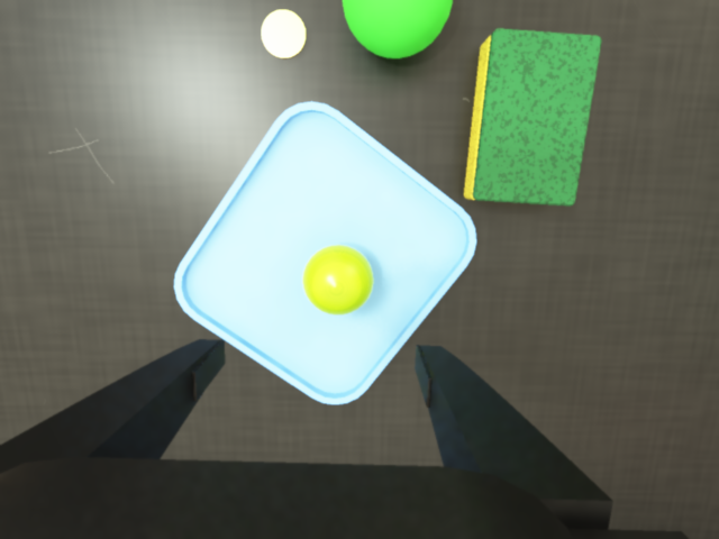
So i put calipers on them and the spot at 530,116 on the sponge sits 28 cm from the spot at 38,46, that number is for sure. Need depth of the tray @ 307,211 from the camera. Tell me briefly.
The camera is 24.8 cm from the tray @ 307,211.
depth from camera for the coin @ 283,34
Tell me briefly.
That's 22.9 cm.
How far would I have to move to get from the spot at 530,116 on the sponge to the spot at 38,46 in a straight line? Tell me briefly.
From what you told me, 28 cm.
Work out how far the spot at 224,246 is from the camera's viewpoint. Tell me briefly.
It's 25.2 cm away.
